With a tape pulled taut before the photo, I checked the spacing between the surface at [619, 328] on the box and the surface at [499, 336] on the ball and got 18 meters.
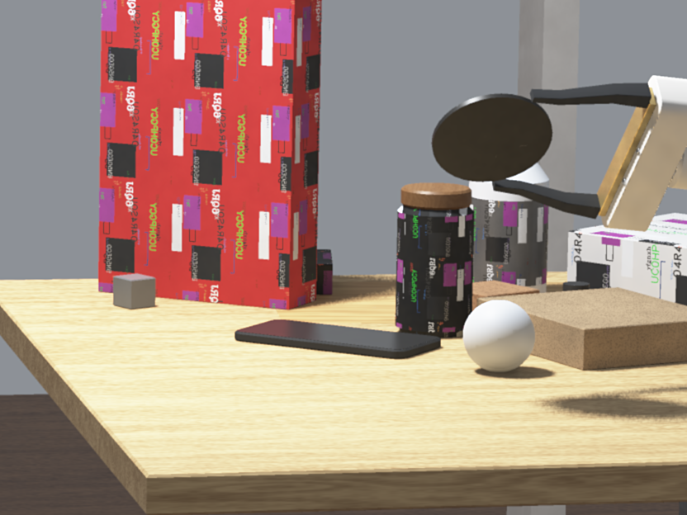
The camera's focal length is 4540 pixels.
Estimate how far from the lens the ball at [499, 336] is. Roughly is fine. The ball at [499, 336] sits about 3.6 meters away.
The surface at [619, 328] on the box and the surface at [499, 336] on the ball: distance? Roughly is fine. I think there's been a mix-up: it looks like 0.1 meters, not 18 meters.
